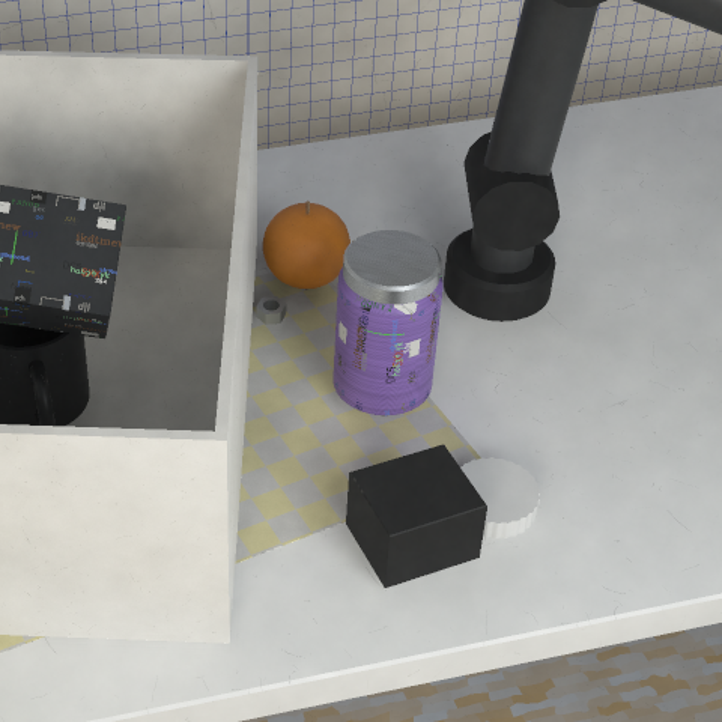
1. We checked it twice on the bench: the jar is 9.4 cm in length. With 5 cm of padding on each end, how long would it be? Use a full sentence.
That would be 19.4 cm.
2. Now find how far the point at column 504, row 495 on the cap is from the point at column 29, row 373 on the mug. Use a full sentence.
A straight line from the point at column 29, row 373 on the mug to the point at column 504, row 495 on the cap would be 23.6 cm long.
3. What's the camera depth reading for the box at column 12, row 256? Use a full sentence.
Along the camera's viewing axis, the box at column 12, row 256 is 68.9 cm out.
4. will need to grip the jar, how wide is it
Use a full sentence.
The true width of the jar is 4.9 cm.
